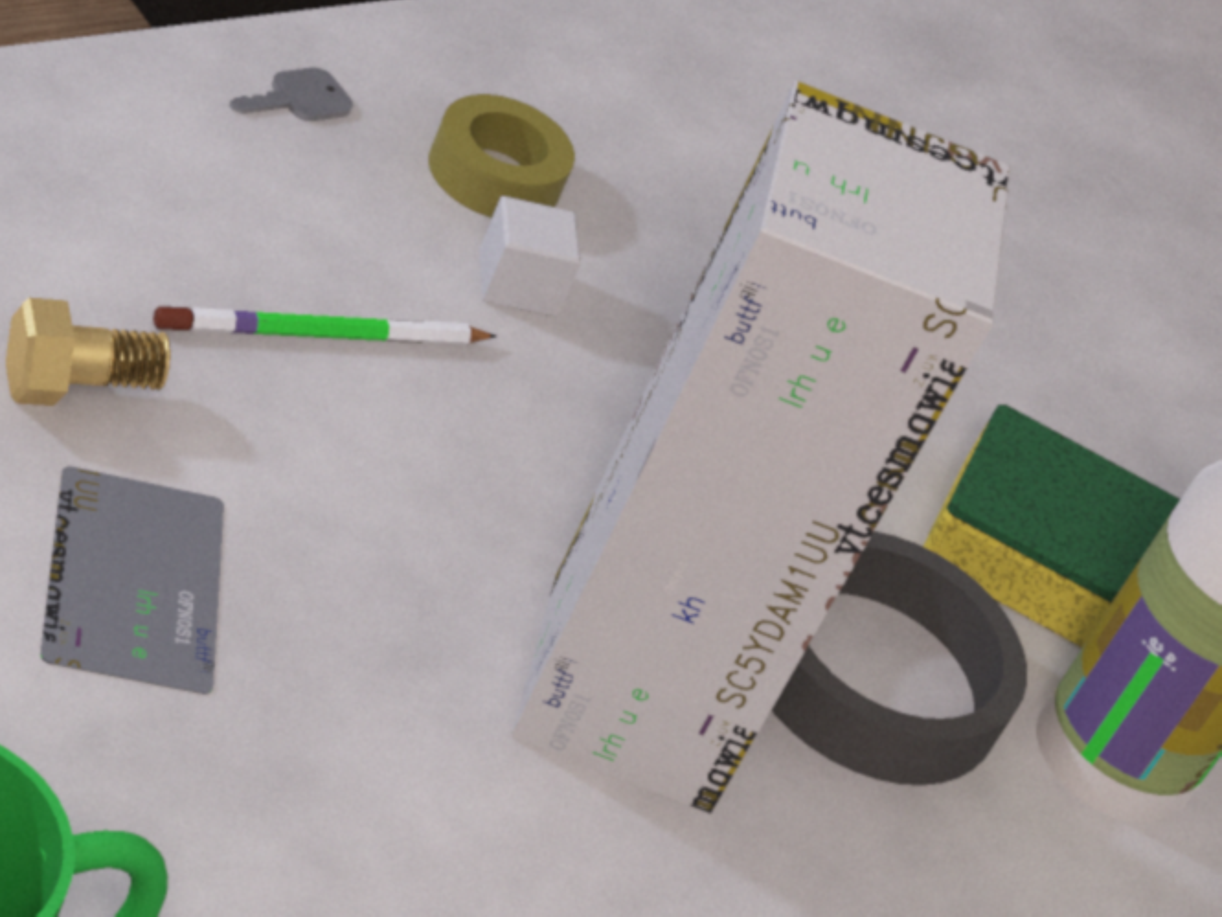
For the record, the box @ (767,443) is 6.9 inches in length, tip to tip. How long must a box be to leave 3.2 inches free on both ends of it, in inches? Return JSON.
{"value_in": 13.3}
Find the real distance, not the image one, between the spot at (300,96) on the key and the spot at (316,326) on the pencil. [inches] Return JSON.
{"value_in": 4.2}
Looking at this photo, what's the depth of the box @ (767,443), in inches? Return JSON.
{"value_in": 25.7}
